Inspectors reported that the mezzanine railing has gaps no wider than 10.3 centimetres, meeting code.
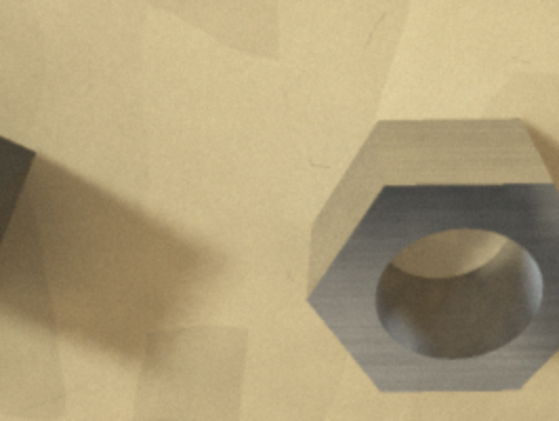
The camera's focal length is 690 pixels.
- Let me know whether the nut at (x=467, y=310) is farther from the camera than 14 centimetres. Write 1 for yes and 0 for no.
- 0
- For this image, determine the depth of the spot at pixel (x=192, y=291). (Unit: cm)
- about 12.8 centimetres
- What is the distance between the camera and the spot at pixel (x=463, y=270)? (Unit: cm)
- about 12 centimetres
